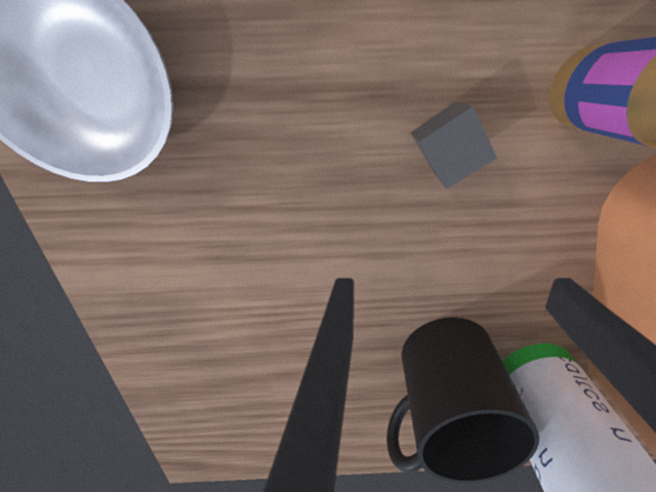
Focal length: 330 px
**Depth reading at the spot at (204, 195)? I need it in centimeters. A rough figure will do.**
22 cm

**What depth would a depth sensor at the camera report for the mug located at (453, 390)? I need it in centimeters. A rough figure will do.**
20 cm

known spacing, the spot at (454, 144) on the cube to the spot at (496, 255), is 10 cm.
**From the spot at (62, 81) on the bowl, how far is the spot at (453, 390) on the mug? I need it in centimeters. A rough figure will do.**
28 cm

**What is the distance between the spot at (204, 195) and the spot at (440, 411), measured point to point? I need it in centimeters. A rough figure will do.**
19 cm

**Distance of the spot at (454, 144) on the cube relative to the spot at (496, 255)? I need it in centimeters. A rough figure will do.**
10 cm

